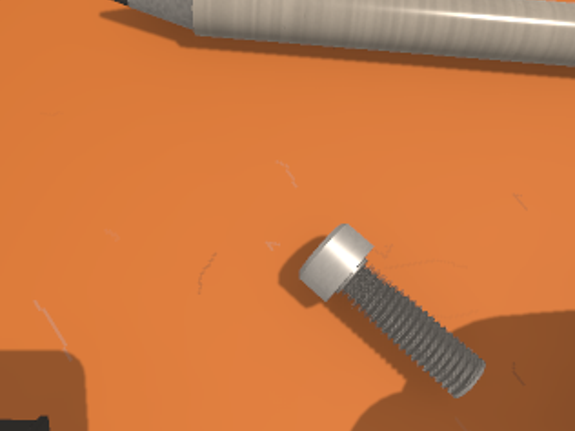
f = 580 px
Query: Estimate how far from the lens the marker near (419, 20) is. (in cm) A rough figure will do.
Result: 13 centimeters
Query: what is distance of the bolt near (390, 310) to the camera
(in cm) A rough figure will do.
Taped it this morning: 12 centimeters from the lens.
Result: 12 centimeters
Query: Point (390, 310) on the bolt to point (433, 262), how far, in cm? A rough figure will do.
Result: 2 centimeters
